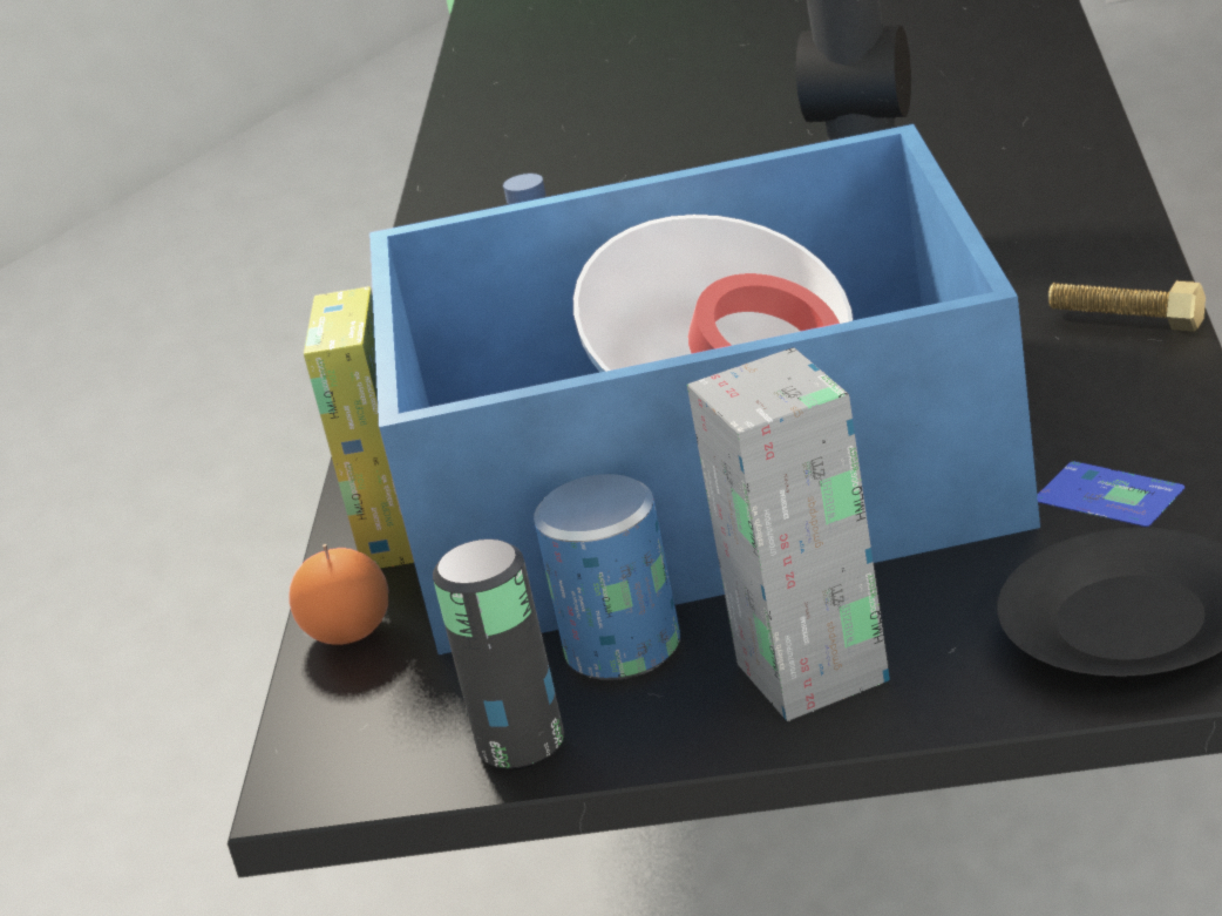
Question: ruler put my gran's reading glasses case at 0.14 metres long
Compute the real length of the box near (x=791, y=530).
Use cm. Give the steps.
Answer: Depth ≈ 139.3 cm
Opposite edges: (762, 359), (825, 705)
Apparent span = sqrt((825 - 762)^2 + (705 - 359)^2) = 352 px
Focal length ≈ 2380 px
Actual span = depth * apparent span / focal length = 139.3 * 352 / 2380 = 20.6 cm
